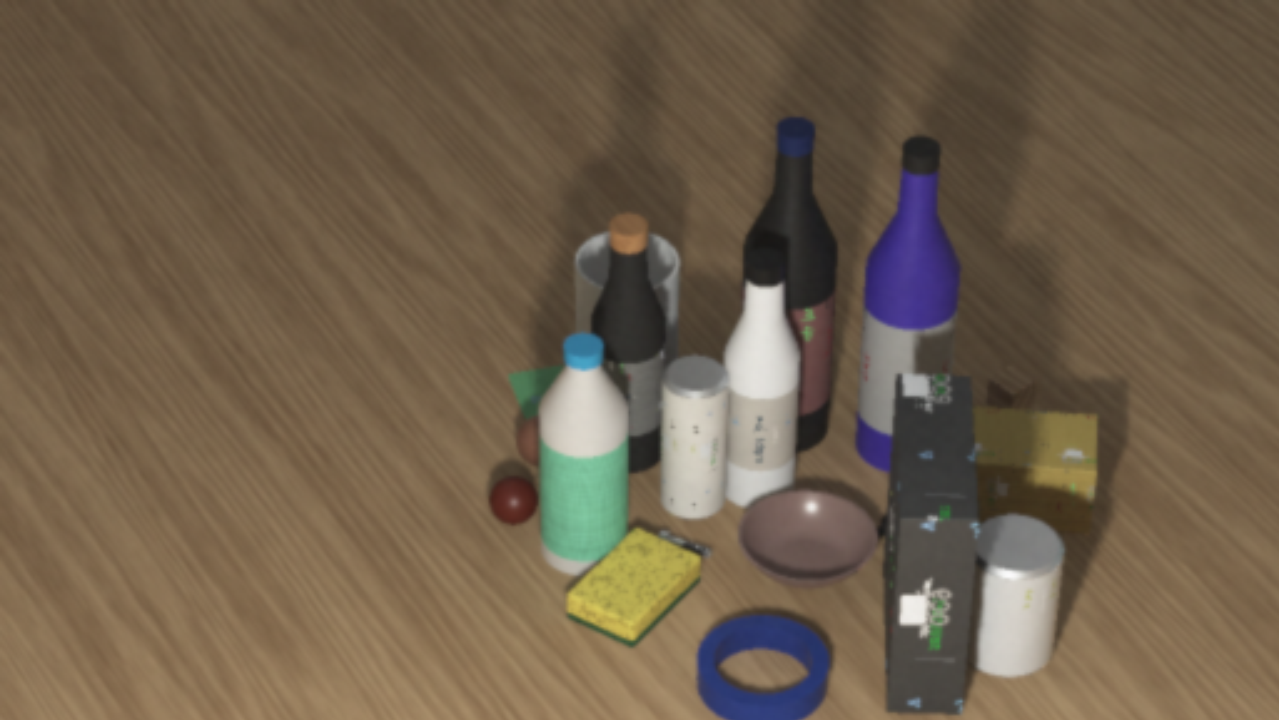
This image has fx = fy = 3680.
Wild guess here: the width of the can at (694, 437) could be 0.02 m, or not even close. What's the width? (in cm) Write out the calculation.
Depth ≈ 292.6 cm
Edges: (661, 438), (726, 438)
Span in pixels = 726 − 661 = 65 px
True span = depth × span in pixels ÷ focal length = 292.6 × 65 ÷ 3680 = 5.2 cm
